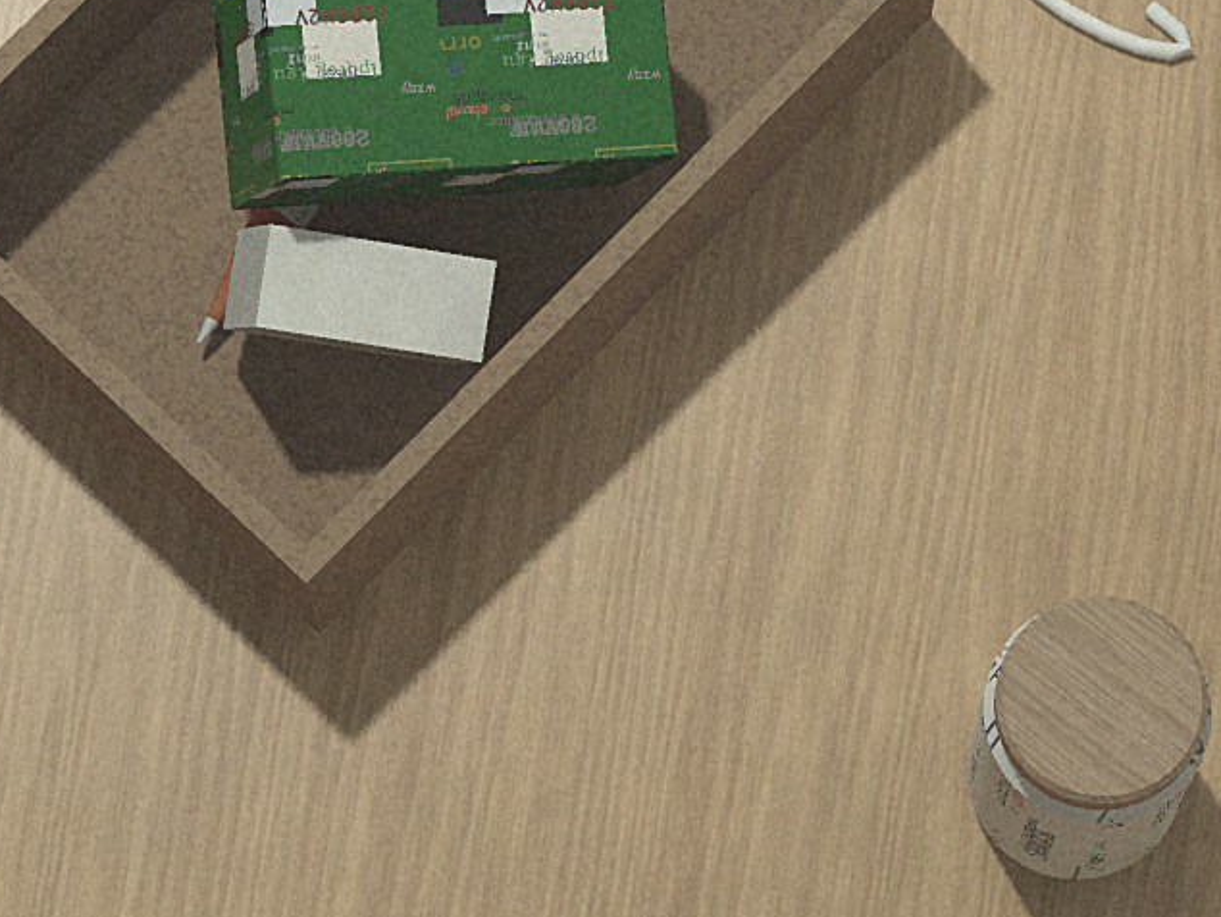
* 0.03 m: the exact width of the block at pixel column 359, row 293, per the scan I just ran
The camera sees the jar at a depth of 1.54 m.
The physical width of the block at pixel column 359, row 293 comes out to 0.03 m.
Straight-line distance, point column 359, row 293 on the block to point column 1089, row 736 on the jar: 0.25 m.
